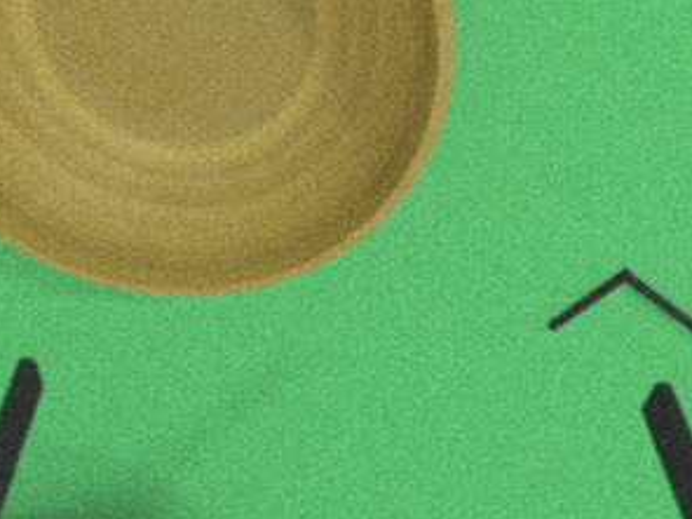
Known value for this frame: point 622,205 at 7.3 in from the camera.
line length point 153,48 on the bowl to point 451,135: 2.6 in
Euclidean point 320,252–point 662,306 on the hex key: 4 in
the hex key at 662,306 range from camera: 8 in
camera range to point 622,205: 7.3 in
